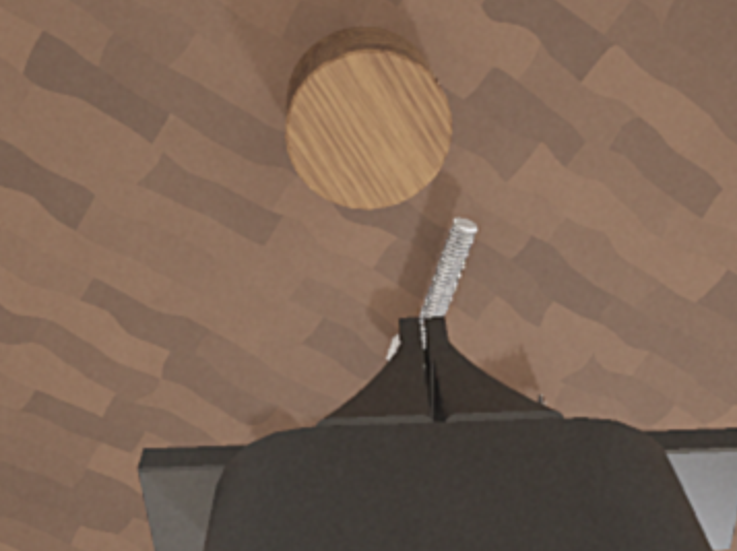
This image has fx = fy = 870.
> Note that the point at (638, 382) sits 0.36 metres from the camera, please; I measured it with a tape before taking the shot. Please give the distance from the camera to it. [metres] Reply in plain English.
Seen from the camera, the point at (638, 382) lies at a depth of 0.36 metres.
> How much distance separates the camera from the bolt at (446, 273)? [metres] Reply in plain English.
The bolt at (446, 273) is at a depth of 0.312 metres.
